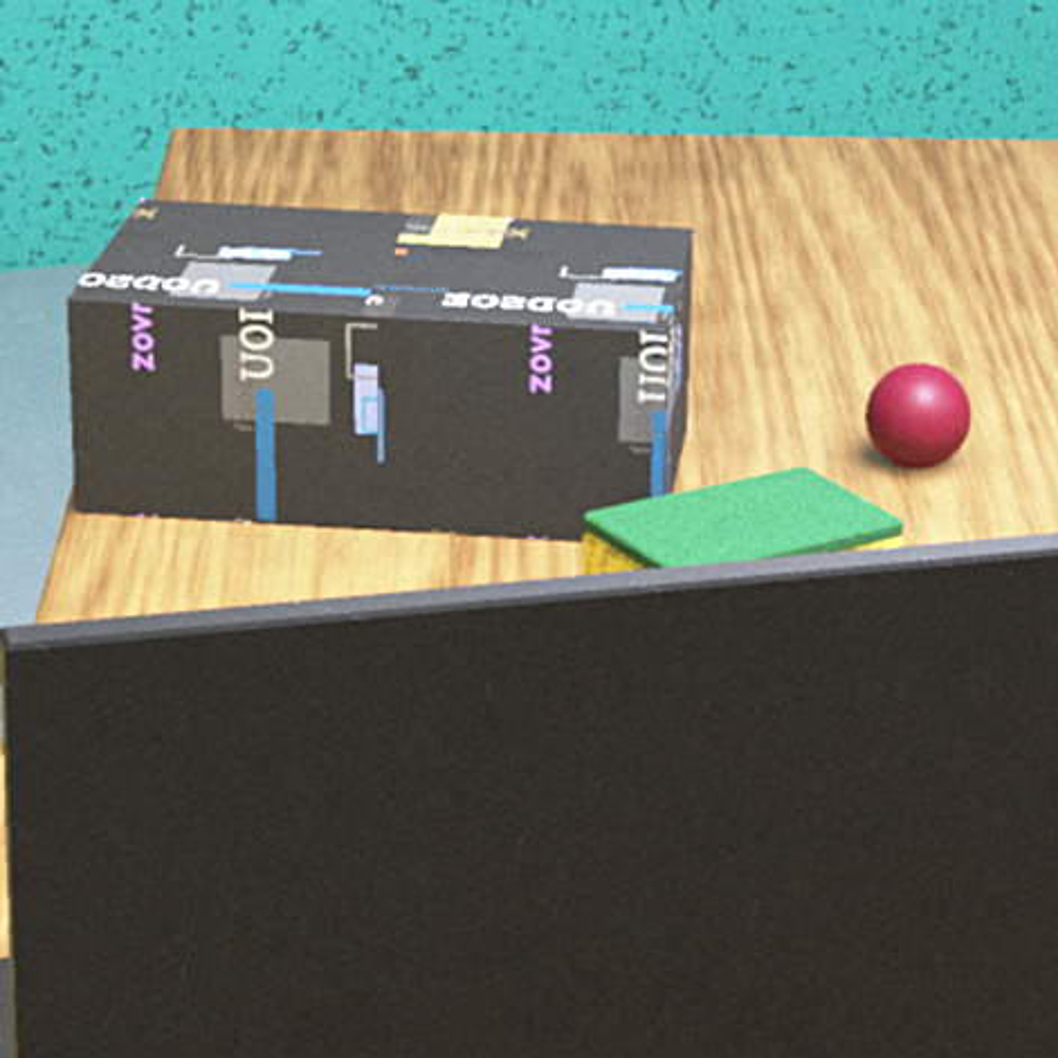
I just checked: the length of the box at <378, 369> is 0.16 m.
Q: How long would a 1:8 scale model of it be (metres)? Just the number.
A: 0.02
